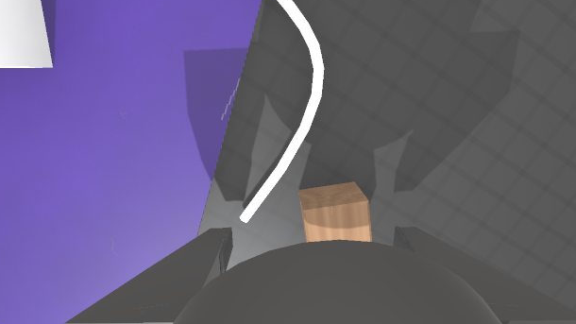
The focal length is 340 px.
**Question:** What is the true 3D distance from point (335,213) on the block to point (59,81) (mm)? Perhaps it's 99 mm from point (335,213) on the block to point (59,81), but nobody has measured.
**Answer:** approximately 131mm

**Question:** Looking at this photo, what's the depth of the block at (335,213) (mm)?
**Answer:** approximately 139mm

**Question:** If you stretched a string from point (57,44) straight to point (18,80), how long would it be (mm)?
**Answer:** approximately 24mm

